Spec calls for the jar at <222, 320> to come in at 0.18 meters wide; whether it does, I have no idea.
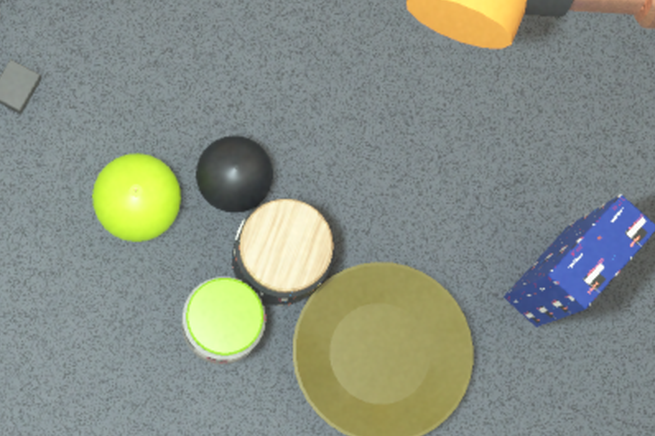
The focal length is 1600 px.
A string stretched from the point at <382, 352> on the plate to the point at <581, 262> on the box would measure 0.23 meters.
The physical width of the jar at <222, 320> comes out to 0.07 meters.
